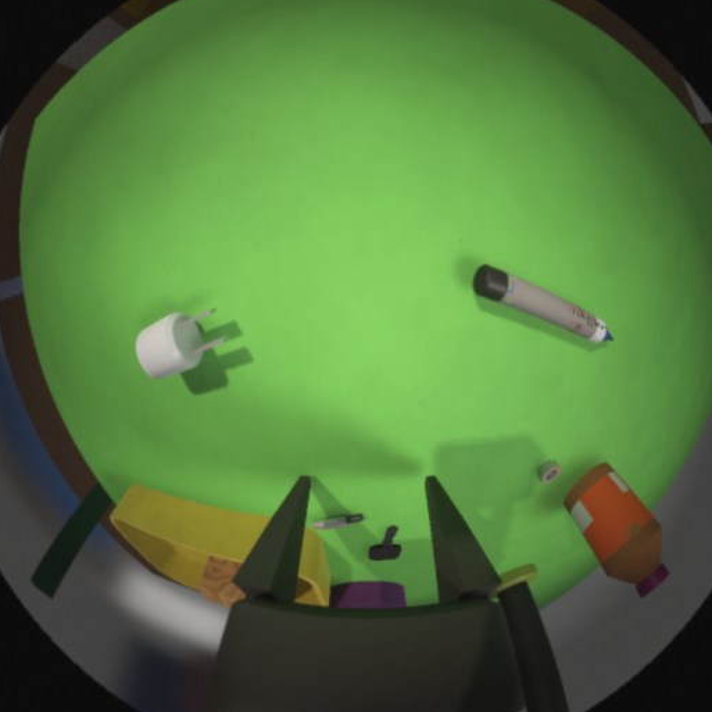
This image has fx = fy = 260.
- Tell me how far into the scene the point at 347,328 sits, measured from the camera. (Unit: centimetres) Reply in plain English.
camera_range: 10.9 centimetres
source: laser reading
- From what you told me, 10.9 cm.
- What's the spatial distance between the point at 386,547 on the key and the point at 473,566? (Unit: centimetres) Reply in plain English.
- It comes to 12.9 cm.
